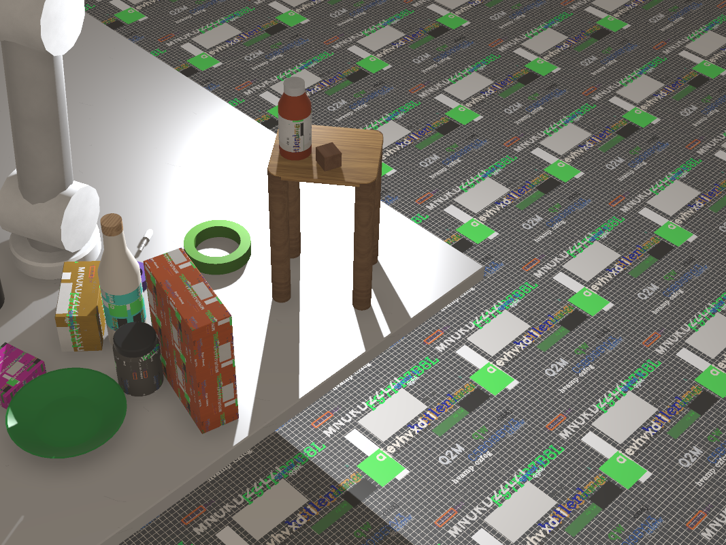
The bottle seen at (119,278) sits 1.74 m from the camera.
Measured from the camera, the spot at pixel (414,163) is 3.29 m away.
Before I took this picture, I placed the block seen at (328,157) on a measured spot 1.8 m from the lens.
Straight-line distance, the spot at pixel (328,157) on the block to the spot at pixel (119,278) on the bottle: 0.36 m.
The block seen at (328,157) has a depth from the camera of 1.8 m.
